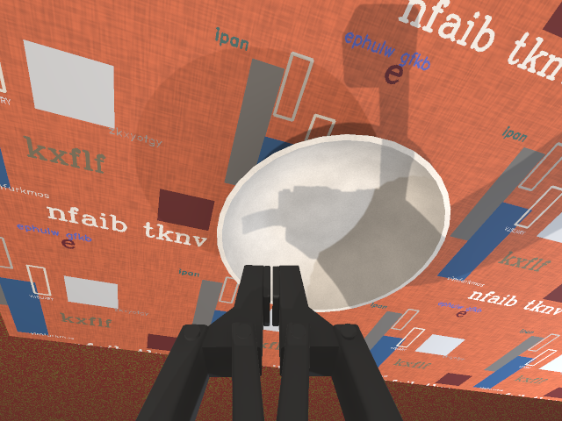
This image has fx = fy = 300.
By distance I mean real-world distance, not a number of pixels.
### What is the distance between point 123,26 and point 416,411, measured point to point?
263 cm

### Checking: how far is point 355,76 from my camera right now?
15.9 cm

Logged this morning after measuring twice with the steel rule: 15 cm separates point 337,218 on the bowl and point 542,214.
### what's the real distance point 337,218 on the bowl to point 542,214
15 cm

